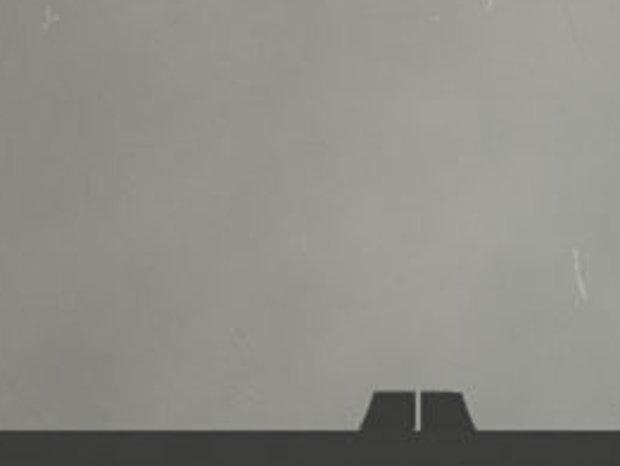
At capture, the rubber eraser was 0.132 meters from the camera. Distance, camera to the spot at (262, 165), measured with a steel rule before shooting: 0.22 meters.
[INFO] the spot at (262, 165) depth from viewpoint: 0.22 meters
